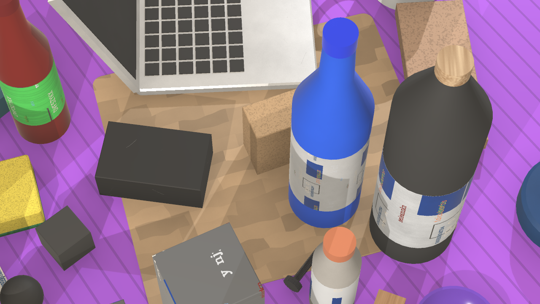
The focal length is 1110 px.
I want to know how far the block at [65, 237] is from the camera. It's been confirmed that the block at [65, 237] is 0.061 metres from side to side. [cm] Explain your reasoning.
Actual span = 6.1 cm, as given
Edge pixels: (47, 251), (83, 224)
Apparent span = √((83 - 47)² + (251 - 224)²) = 45 px
Distance from the camera = focal length · actual span / apparent span = 1110 · 6.1 / 45 = 150.5 cm
